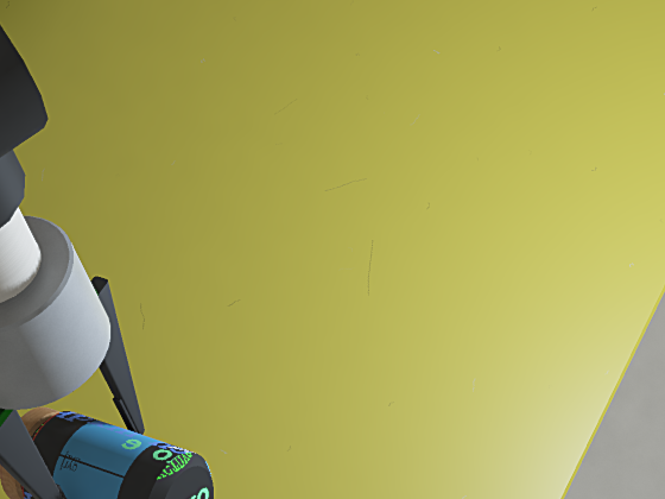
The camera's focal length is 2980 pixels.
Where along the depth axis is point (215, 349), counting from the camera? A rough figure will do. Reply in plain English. 2 metres or so.
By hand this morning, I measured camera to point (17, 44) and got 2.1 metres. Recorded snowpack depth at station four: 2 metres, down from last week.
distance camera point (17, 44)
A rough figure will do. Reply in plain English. The depth is 2.1 metres.
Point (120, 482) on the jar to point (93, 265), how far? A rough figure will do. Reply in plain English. Straight line: 0.4 metres.
